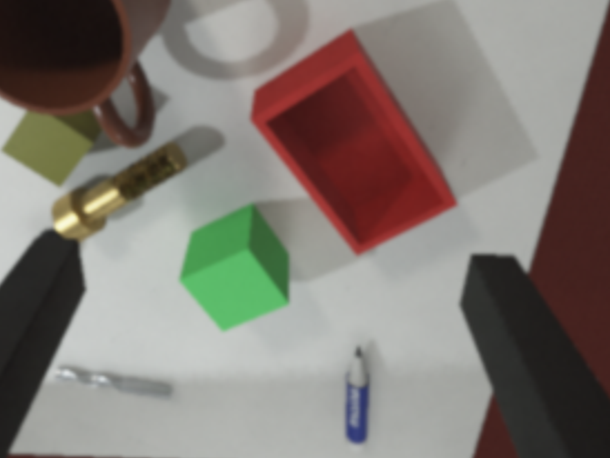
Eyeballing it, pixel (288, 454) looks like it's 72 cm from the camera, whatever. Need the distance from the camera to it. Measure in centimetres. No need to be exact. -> Around 52 cm.
